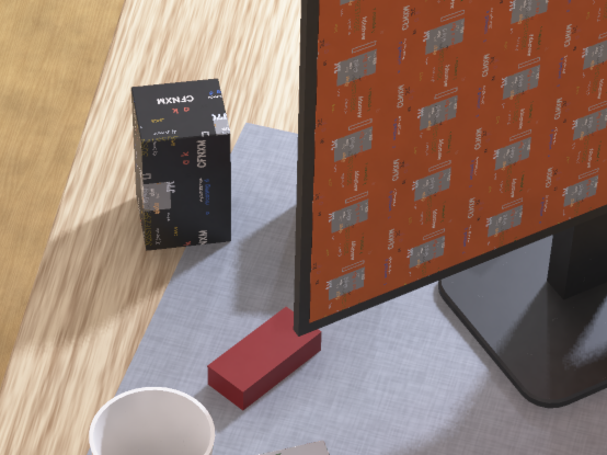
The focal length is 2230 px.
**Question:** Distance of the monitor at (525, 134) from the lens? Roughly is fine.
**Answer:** 164 centimetres.

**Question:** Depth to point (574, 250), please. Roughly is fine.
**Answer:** 179 centimetres.

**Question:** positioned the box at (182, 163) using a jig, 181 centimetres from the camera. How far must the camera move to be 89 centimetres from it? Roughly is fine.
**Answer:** 92 centimetres.

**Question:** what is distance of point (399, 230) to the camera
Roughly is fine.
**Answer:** 164 centimetres.

